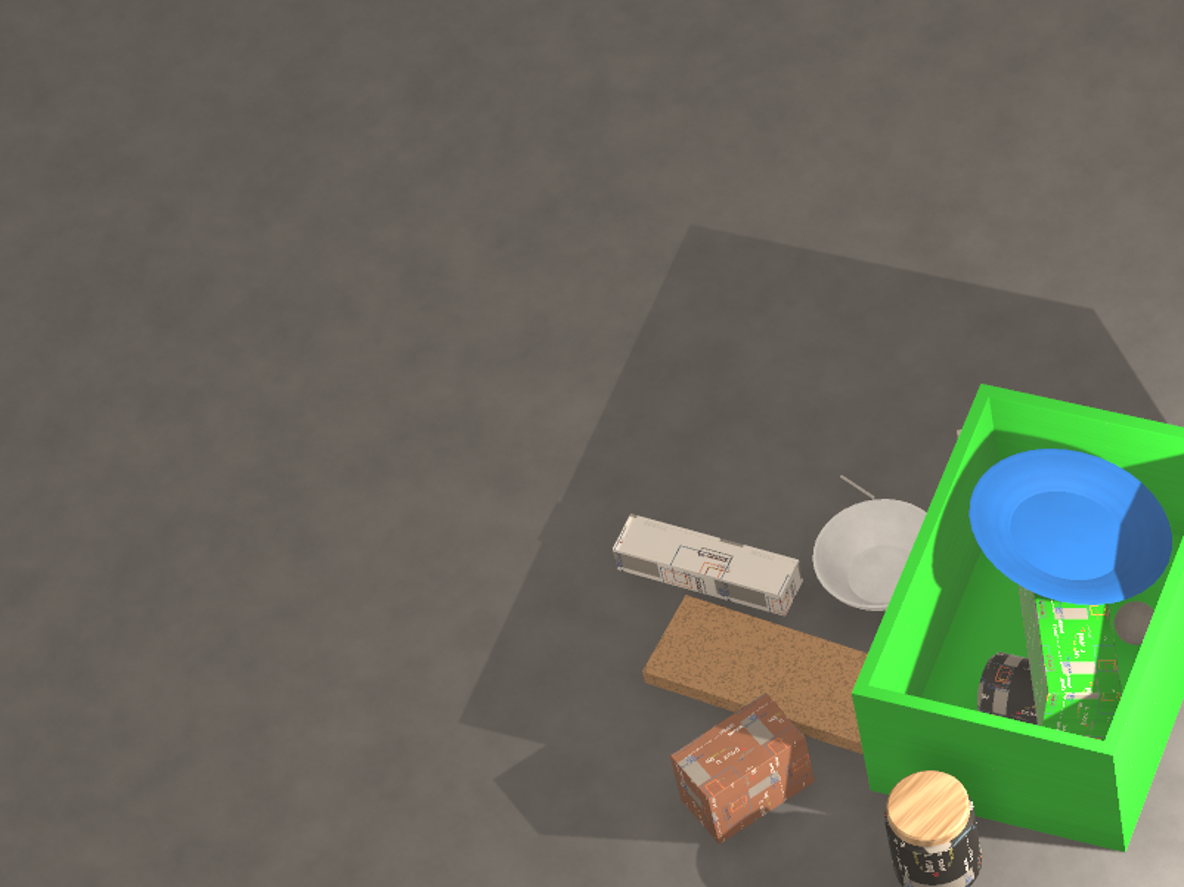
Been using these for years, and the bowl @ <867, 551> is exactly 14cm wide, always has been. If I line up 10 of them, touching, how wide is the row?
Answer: 140cm
